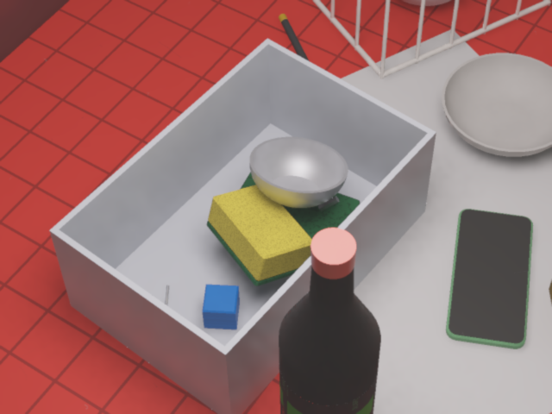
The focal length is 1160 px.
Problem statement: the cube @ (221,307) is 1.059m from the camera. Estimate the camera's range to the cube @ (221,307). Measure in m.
It's 1.059m, as stated.
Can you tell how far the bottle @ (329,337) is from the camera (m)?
Depth: 0.82m.
